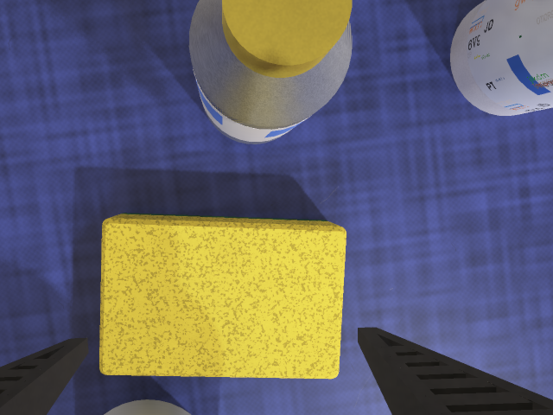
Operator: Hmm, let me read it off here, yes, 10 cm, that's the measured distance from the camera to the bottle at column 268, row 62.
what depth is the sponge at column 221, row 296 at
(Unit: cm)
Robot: 17.9
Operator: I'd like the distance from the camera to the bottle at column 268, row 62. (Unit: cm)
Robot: 10
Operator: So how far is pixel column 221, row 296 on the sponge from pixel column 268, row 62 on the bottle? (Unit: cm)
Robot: 10.6
